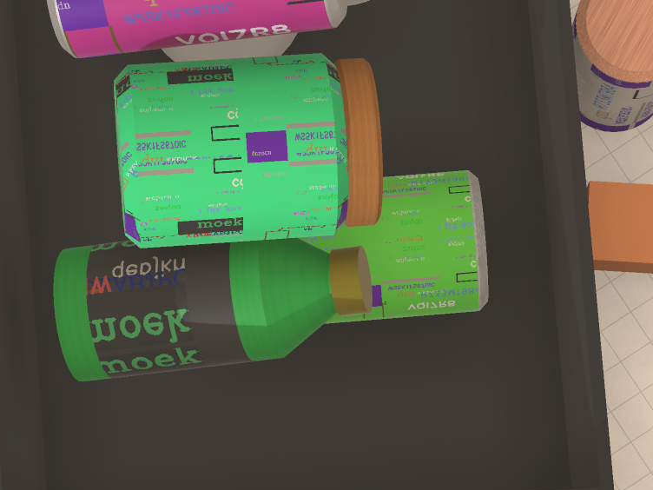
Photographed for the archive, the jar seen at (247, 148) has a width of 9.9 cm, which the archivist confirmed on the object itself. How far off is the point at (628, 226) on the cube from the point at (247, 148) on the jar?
28.5 cm.
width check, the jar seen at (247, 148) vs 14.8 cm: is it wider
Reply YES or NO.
NO.
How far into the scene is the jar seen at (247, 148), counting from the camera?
152.8 cm.
